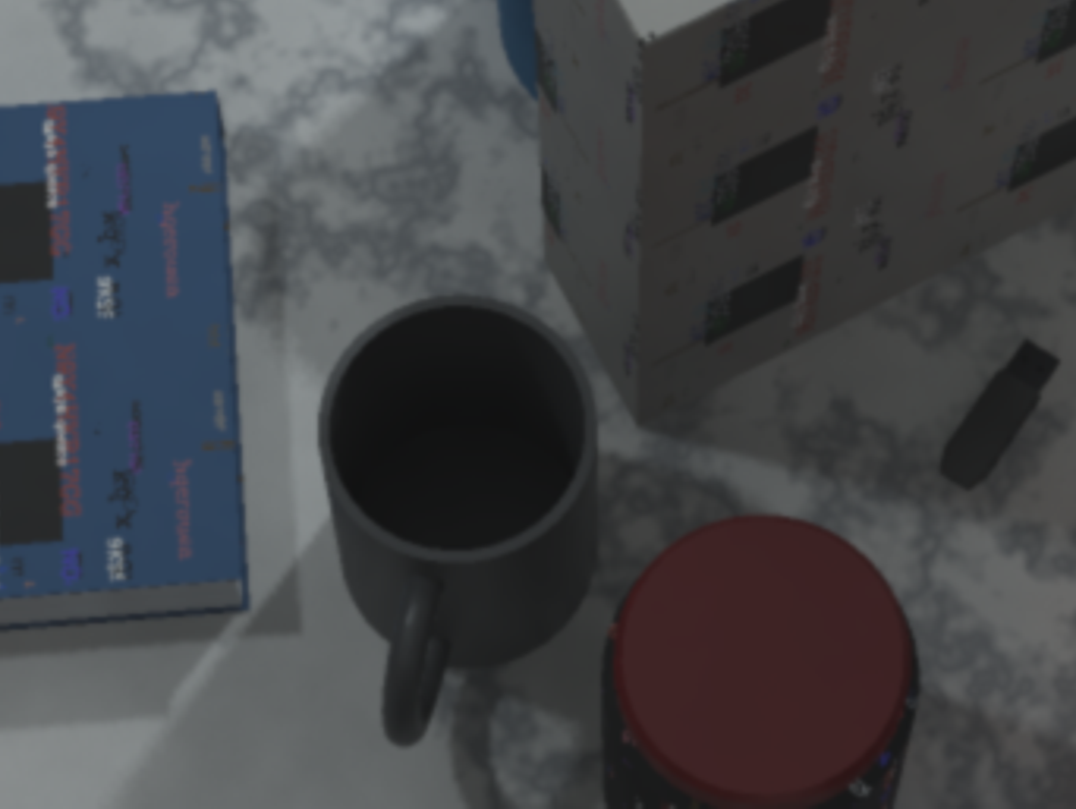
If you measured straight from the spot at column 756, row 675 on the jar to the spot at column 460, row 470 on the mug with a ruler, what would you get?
roughly 17.7 centimeters
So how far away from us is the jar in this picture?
The depth is 118.5 centimeters.
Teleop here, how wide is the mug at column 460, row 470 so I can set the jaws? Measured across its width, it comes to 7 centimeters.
7 centimeters
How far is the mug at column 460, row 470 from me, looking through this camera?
133.6 centimeters.
